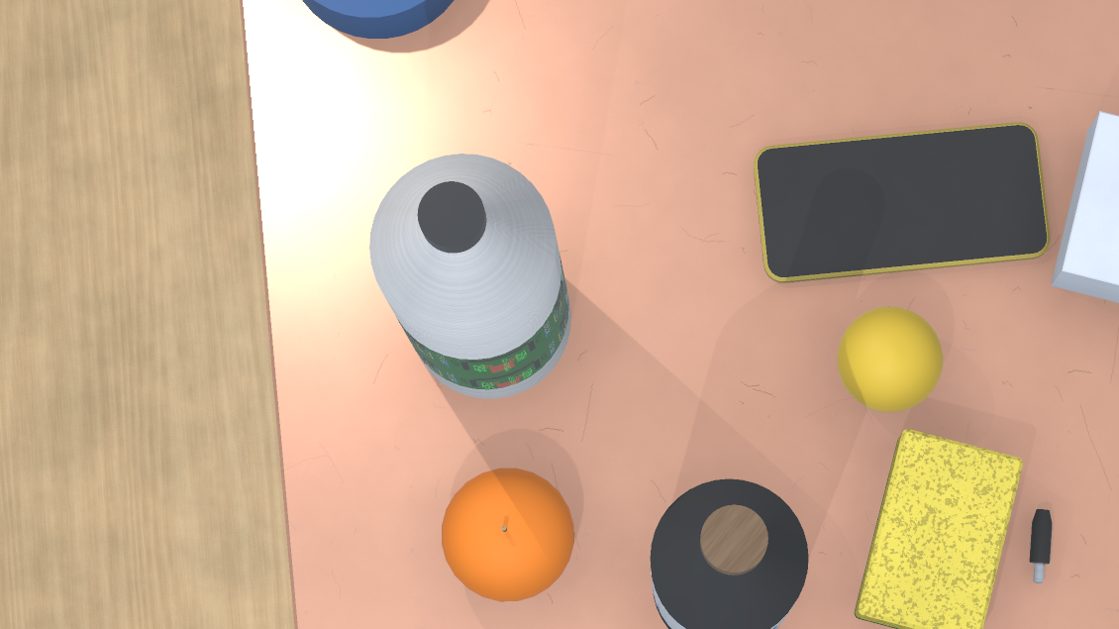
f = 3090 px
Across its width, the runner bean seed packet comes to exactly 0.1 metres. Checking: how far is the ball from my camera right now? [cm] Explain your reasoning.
Real size ≈ 5.6 cm
Opposite edges: (837, 359), (942, 359)
Size in the image = 942 − 837 = 105 px
Depth = focal length × real size ÷ size in the image = 3090 × 5.6 ÷ 105 = 164.8 cm
